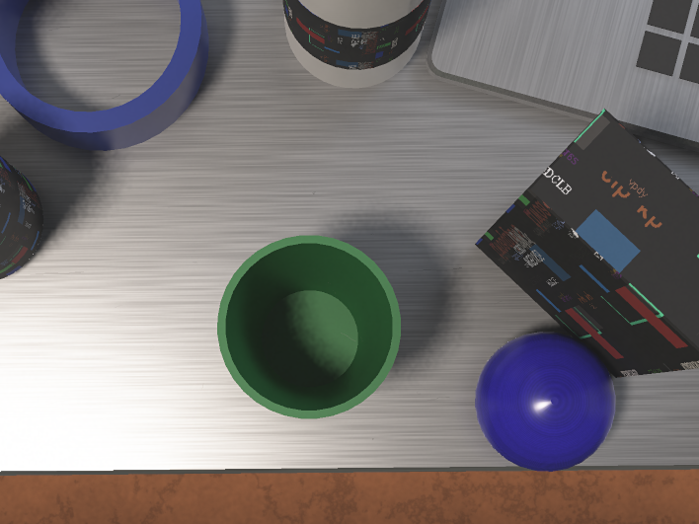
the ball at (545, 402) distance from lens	66.7 cm
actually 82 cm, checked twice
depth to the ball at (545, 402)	82 cm
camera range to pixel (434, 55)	89 cm
